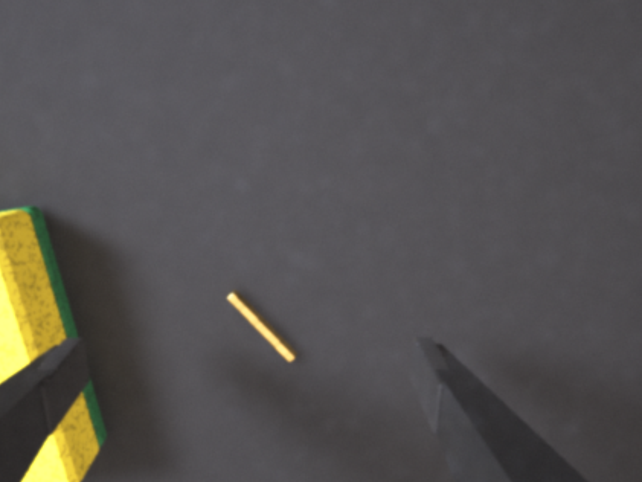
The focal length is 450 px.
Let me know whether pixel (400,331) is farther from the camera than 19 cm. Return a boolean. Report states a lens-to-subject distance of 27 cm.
true
